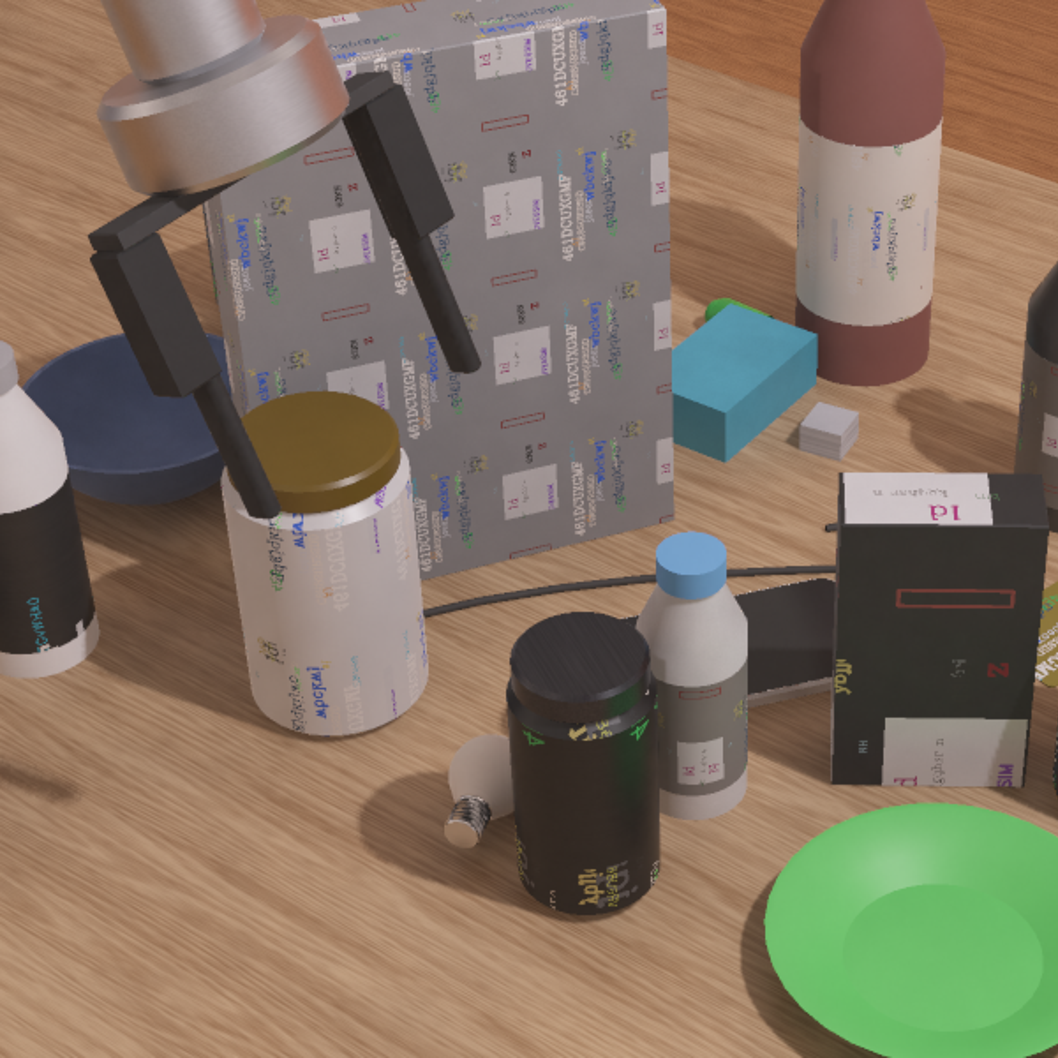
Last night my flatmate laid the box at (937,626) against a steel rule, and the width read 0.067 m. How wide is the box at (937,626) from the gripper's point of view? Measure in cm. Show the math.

Real size = 6.7 cm (given)
No estimate is needed, so the answer is 6.7 cm.
